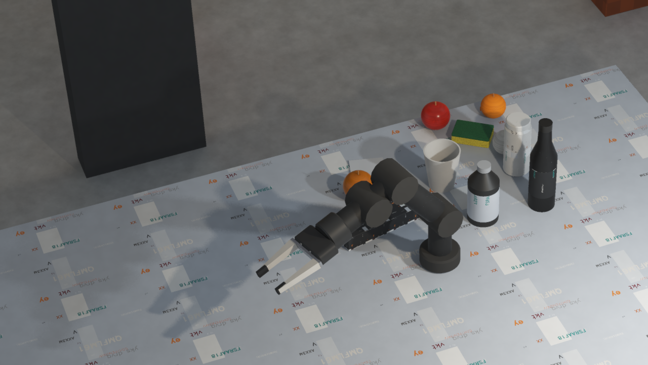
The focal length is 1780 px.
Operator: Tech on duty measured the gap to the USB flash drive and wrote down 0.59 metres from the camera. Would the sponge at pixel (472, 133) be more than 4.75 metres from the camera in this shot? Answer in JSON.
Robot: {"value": false}
